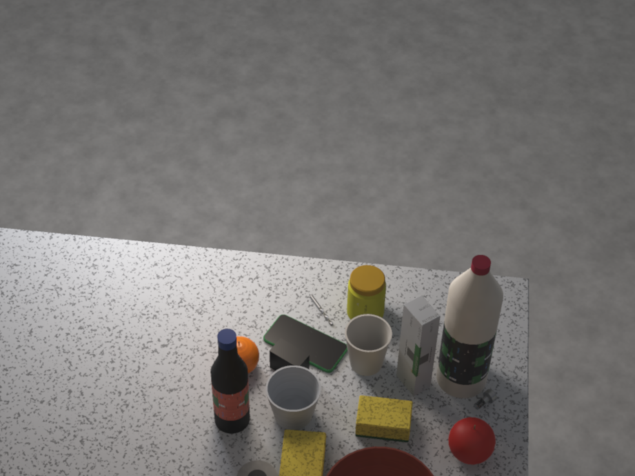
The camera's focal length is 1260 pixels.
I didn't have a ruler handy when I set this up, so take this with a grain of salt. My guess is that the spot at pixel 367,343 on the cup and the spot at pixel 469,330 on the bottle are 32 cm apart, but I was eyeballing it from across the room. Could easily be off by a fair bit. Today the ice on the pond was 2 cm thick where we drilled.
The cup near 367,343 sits 221 cm from the camera.
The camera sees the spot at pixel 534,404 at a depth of 290 cm.
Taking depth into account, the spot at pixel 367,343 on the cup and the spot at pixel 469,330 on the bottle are 25 cm apart.
